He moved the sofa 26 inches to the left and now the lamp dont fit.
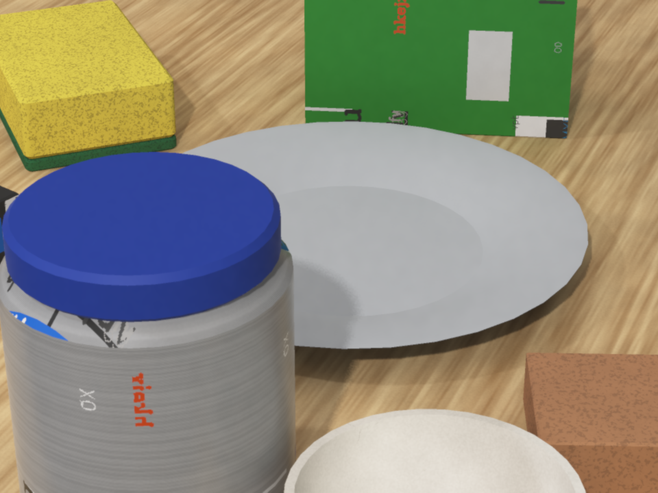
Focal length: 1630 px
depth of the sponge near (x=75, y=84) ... 29.2 inches.
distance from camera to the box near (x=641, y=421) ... 21.2 inches.
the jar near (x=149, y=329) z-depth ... 17.8 inches.
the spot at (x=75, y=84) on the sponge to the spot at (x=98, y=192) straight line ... 10.4 inches.
